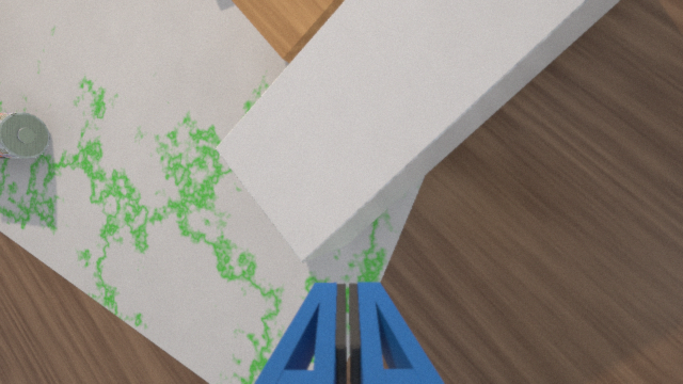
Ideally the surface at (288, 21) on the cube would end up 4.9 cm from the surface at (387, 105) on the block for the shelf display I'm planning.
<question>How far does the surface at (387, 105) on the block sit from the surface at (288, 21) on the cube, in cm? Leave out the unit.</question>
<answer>5</answer>
